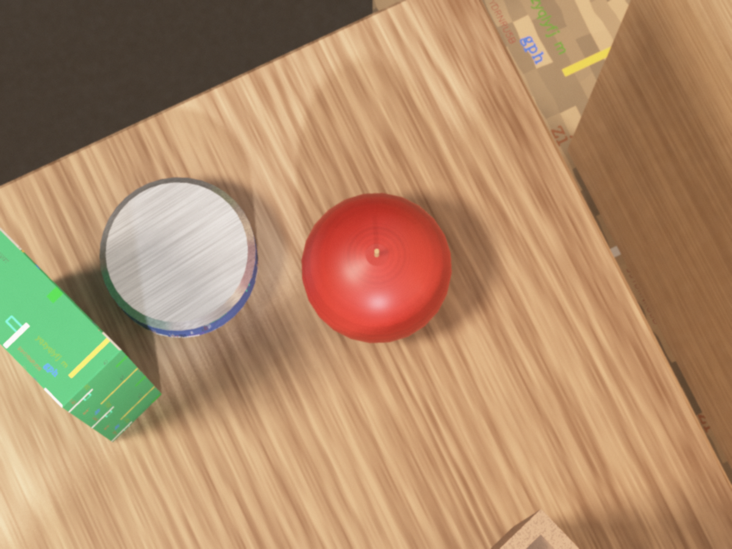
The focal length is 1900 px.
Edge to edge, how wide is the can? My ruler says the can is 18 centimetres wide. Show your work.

True span ≈ 18.0 cm, as given
No estimate is needed, so the answer is 18.0 cm.
